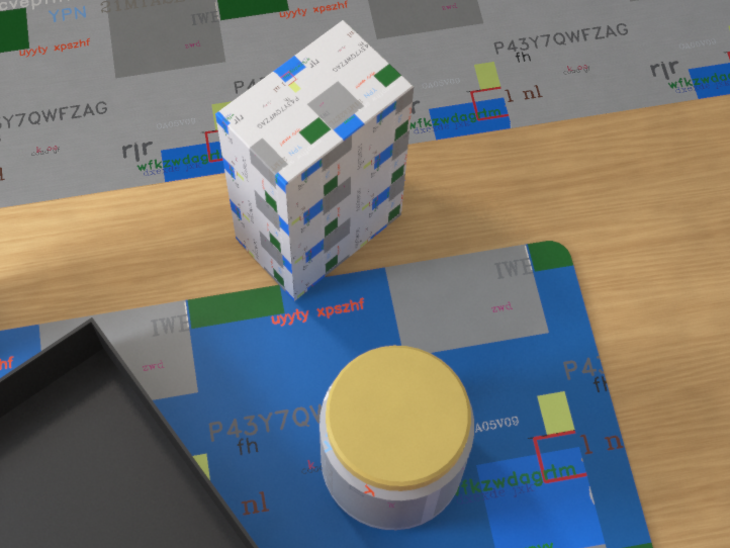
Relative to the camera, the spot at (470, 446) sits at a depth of 75.4 cm.
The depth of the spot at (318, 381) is 85.1 cm.
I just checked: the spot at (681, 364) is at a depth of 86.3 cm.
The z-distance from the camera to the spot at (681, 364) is 86.3 cm.
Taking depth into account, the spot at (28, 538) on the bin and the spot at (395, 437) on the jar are 24.2 cm apart.
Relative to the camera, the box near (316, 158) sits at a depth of 72.5 cm.
